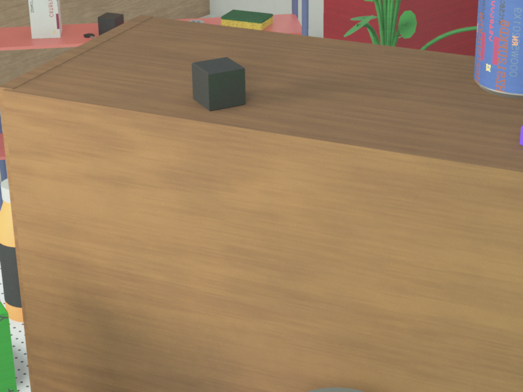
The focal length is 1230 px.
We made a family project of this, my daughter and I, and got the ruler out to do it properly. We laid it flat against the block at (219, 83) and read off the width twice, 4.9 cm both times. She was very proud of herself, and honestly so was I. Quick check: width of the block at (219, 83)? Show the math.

Real size ≈ 4.9 cm (your figure)
There's nothing to calculate: the width is 4.9 cm.
